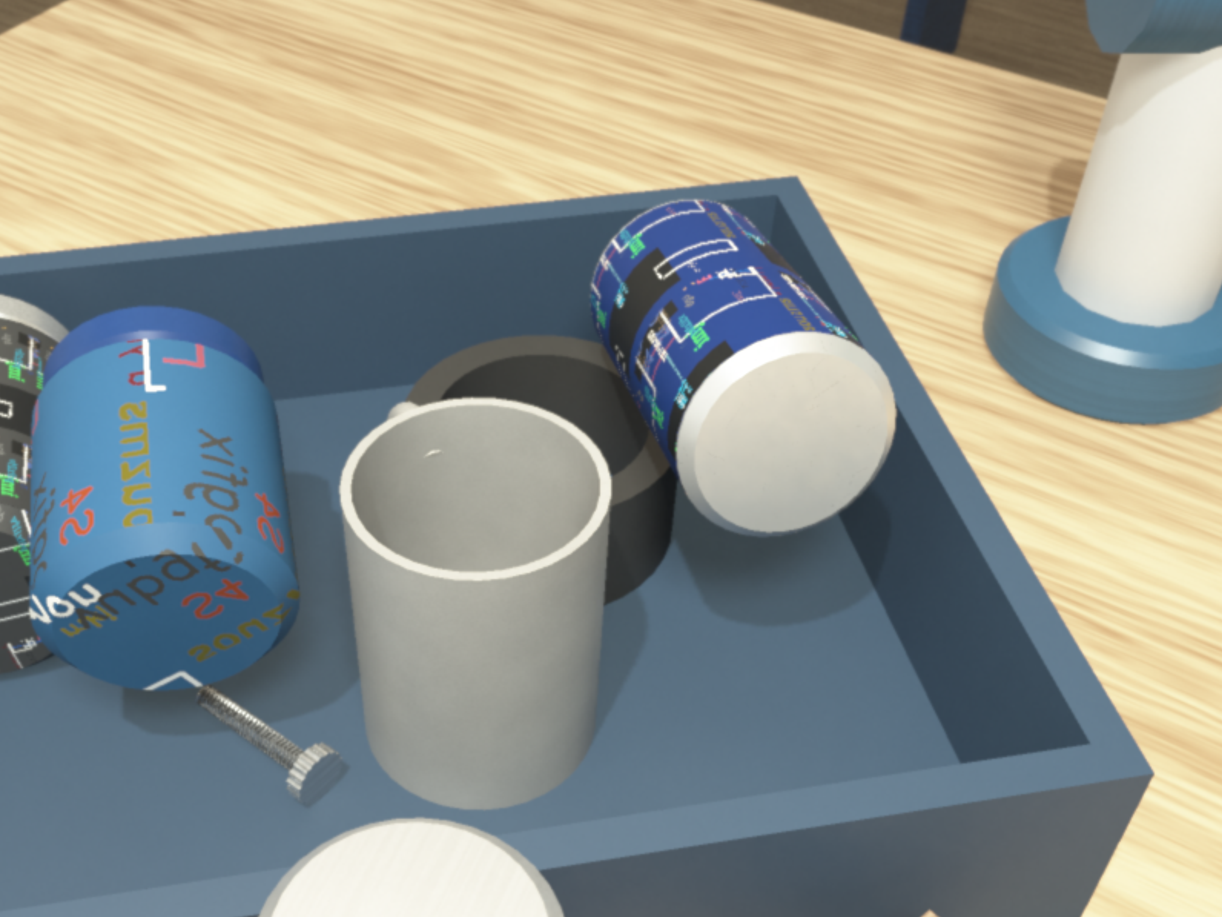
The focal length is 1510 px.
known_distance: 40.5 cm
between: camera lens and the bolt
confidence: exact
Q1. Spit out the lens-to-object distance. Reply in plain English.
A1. Along the camera's viewing axis, the bolt is 40.5 cm out.

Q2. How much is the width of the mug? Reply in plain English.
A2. In reality, the mug is 6.3 cm wide.

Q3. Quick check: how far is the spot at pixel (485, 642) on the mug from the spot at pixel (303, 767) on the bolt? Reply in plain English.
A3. The segment joining the spot at pixel (485, 642) on the mug and the spot at pixel (303, 767) on the bolt has a length of 7.2 cm.

